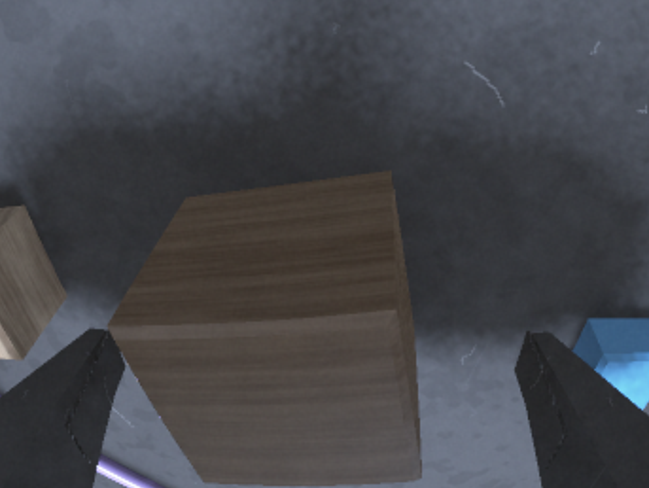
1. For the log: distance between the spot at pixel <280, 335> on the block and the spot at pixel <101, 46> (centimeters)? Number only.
6.3
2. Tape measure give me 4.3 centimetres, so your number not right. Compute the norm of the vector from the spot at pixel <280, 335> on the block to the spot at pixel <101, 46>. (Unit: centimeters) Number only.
4.3
